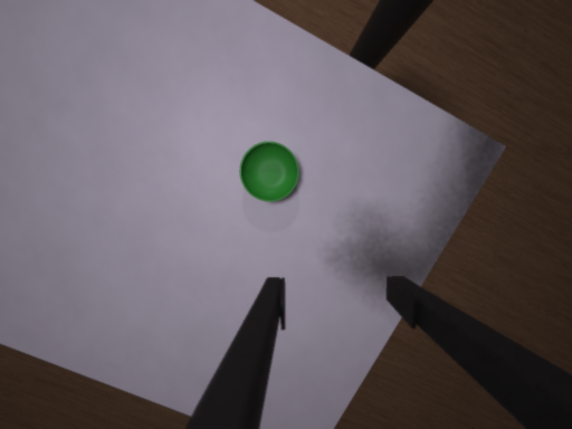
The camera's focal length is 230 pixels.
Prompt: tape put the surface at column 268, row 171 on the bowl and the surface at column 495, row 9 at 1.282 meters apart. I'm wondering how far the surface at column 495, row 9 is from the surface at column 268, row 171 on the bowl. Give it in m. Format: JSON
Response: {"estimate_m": 1.282}

